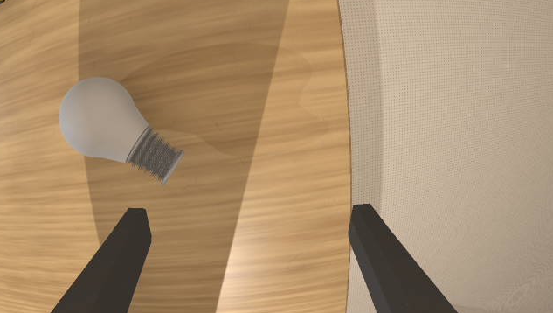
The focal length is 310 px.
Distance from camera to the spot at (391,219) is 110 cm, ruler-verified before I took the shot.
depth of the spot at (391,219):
110 cm
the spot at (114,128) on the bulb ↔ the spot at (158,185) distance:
6.7 cm
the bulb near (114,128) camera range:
14.1 cm
